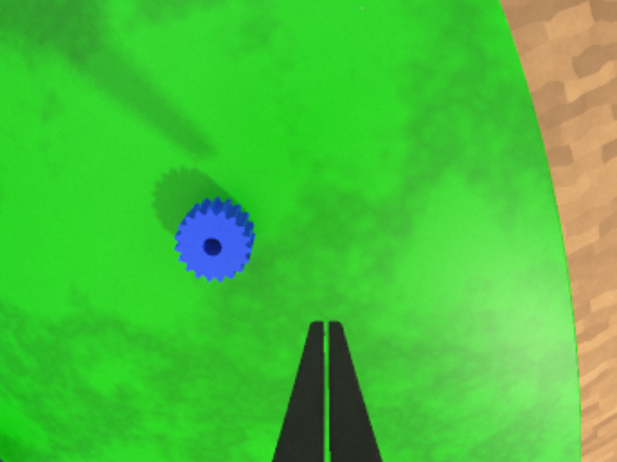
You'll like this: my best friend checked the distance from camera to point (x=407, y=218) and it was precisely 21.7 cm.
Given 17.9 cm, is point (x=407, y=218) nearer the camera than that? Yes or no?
no
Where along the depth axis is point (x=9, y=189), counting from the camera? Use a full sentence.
Along the camera's viewing axis, point (x=9, y=189) is 20.6 cm out.
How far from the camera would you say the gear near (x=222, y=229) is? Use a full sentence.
Measured from the camera, the gear near (x=222, y=229) is 19.6 cm away.
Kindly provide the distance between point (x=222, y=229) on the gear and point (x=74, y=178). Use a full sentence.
The segment joining point (x=222, y=229) on the gear and point (x=74, y=178) has a length of 8.9 cm.
